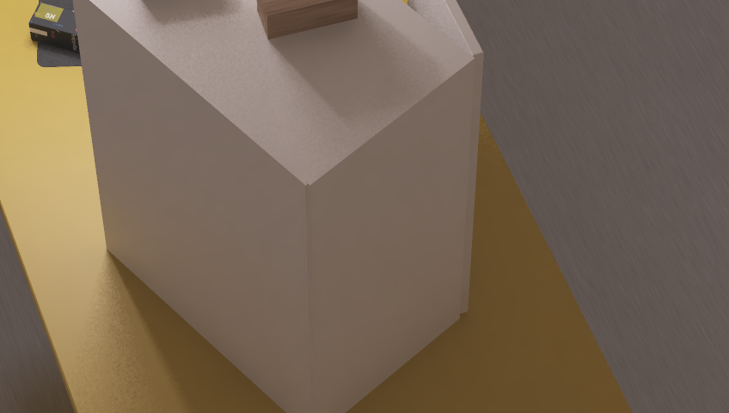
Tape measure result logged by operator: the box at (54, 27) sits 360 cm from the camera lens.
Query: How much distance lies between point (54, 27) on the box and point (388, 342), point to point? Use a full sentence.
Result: The vector from point (54, 27) on the box to point (388, 342) has a length of 70 cm.
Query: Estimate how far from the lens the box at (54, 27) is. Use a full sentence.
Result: Relative to the camera, the box at (54, 27) sits at a depth of 360 cm.
